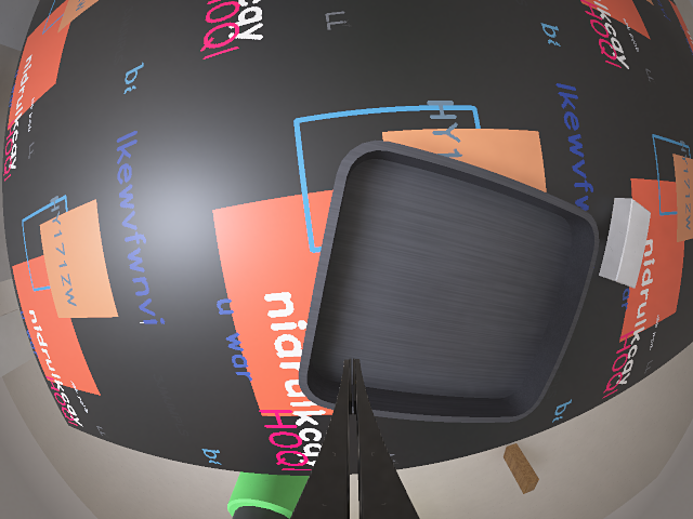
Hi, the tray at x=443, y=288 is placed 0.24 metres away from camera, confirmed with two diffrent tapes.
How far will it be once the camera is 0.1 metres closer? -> 0.14 metres
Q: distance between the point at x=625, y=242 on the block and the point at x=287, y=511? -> about 0.534 metres
